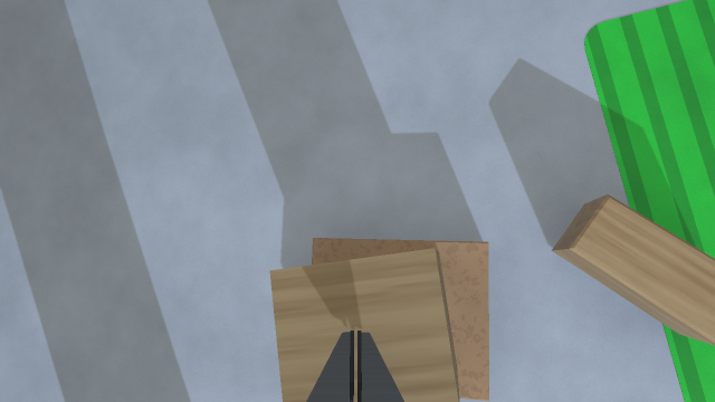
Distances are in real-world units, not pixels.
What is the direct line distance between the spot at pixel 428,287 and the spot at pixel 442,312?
1 cm.
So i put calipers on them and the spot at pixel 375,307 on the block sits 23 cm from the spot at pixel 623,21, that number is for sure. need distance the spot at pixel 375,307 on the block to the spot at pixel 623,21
23 cm.
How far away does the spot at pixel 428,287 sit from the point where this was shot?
16 cm.
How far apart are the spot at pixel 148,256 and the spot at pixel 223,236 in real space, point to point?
6 cm.
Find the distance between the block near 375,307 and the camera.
17 cm.
